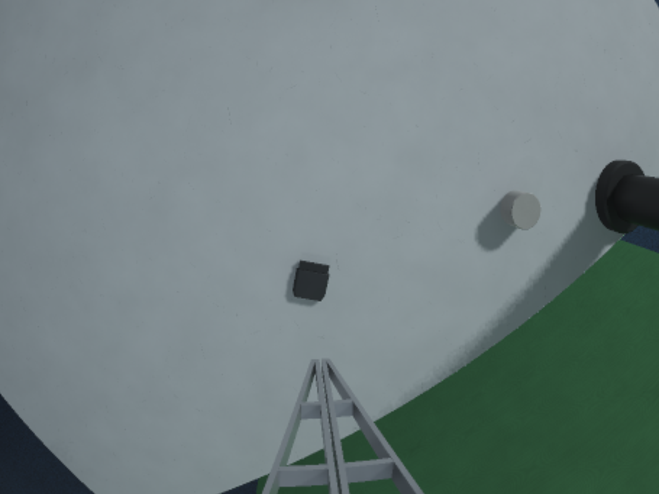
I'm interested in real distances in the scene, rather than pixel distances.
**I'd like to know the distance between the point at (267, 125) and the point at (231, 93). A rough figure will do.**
roughly 5 centimetres

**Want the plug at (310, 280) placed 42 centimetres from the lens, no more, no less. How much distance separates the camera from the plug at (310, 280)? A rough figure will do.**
roughly 39 centimetres

